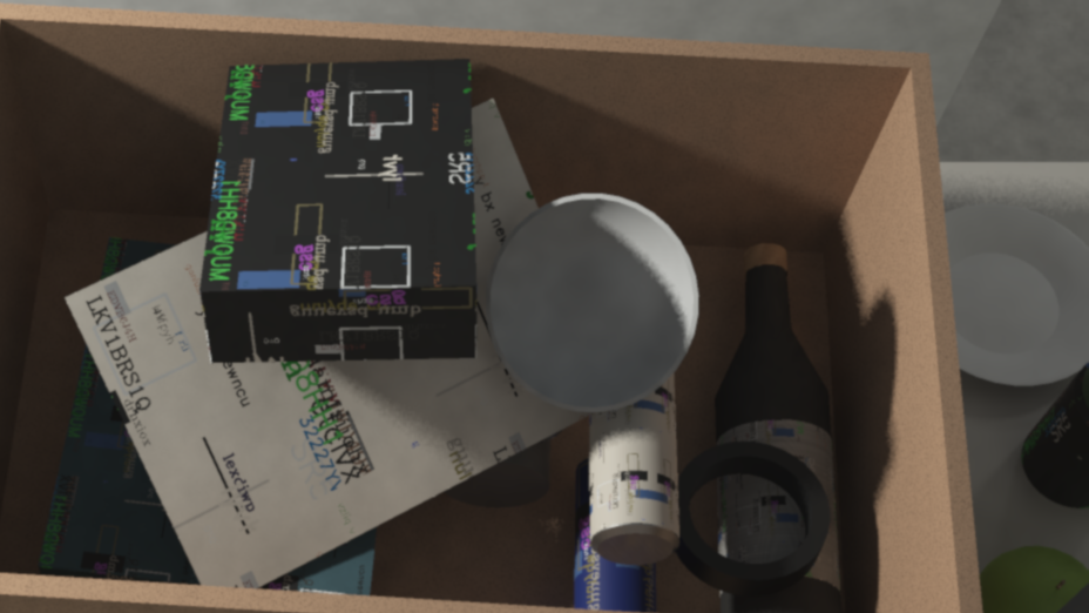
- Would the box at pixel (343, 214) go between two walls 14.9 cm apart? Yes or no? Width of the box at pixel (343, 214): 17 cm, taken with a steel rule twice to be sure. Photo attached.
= No
